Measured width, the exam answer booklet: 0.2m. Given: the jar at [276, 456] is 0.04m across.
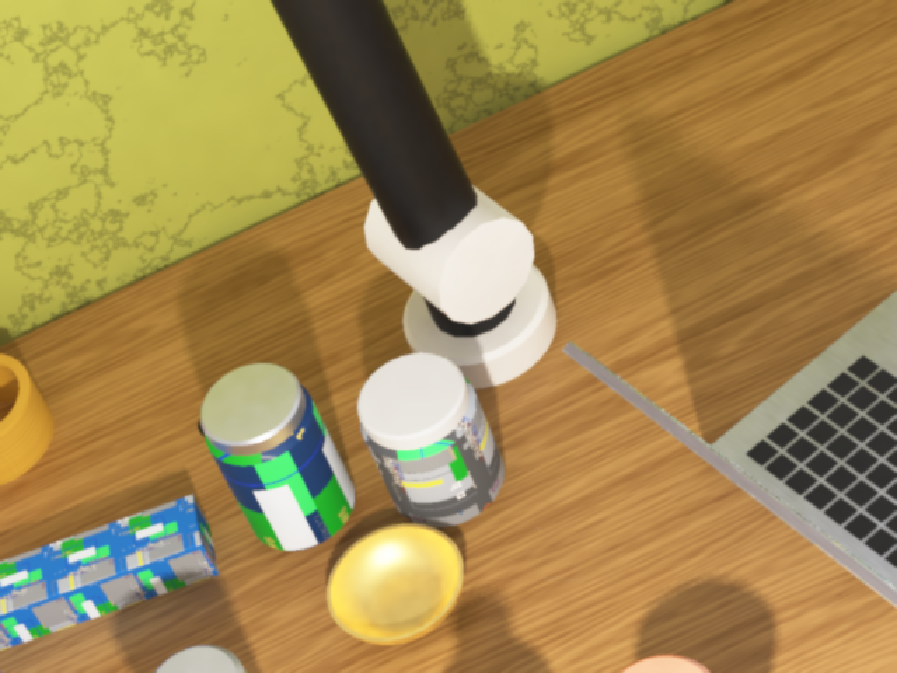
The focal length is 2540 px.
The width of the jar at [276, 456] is 0.04m.
